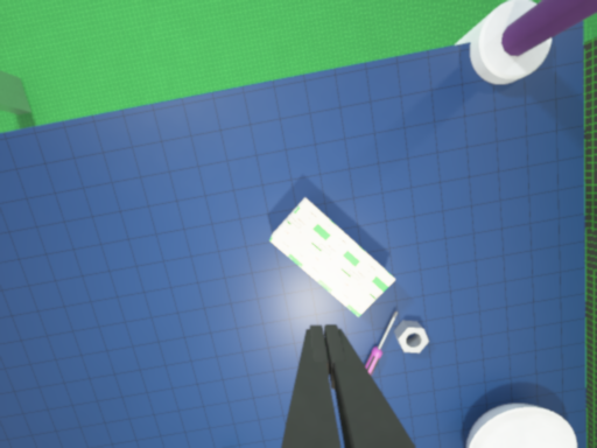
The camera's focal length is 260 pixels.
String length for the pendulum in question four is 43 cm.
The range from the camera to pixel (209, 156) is 35 cm.
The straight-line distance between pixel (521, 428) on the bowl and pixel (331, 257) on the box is 44 cm.
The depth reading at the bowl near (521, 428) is 42 cm.
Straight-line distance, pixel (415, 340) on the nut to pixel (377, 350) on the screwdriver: 6 cm.
